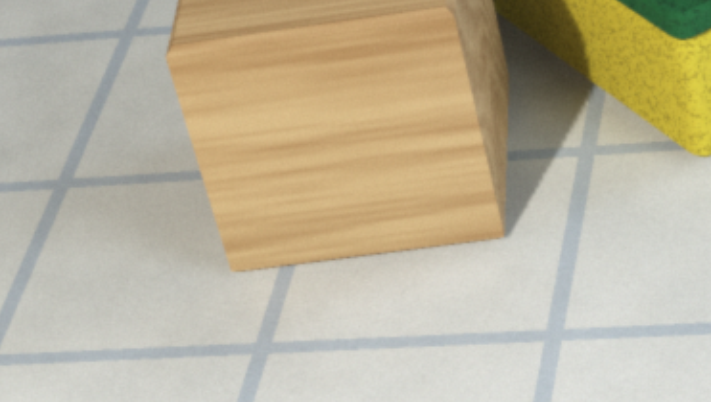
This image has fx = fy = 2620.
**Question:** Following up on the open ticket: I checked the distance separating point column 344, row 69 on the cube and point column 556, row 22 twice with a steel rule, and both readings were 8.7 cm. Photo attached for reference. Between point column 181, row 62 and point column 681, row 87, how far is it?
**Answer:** 11.4 cm

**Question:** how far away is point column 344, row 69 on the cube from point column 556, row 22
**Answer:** 8.7 cm

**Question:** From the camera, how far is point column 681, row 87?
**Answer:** Depth: 59.5 cm.

